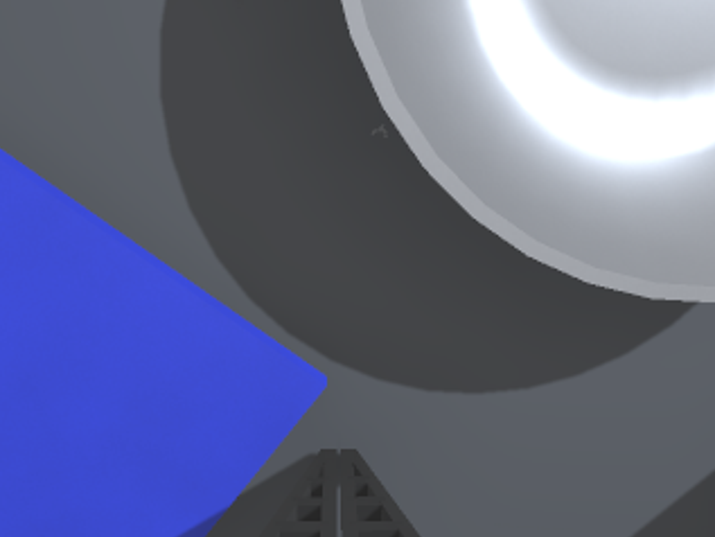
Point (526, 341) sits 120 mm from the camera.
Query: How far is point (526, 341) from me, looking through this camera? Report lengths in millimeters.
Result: 120 mm
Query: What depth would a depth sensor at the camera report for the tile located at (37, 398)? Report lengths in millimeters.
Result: 113 mm
